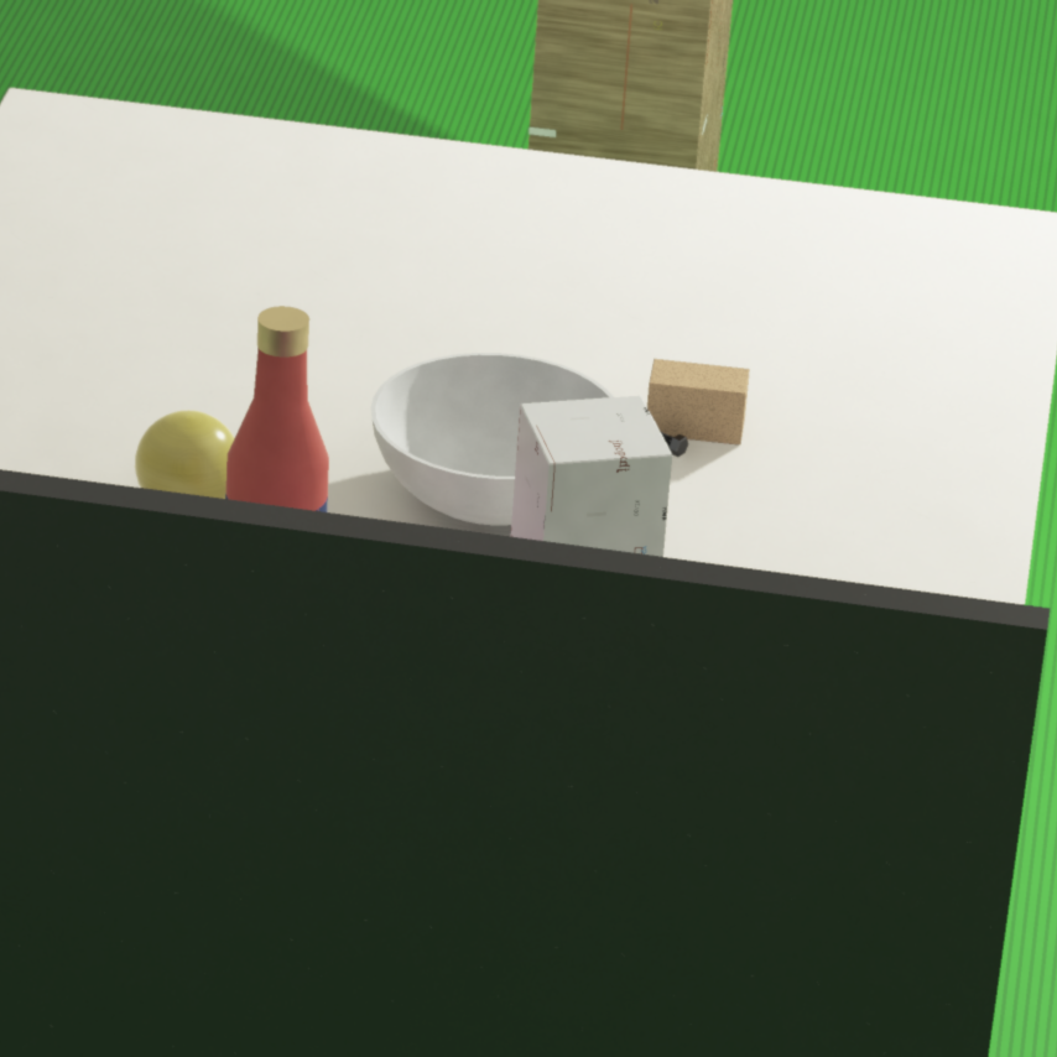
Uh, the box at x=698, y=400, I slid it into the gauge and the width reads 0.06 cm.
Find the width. That 0.06 cm doesn't fit this picture. I'd estimate 0.06 meters.
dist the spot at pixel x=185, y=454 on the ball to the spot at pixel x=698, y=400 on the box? ~0.36 meters
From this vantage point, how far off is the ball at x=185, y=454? ~2.97 meters
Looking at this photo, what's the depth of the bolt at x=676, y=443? ~3.09 meters
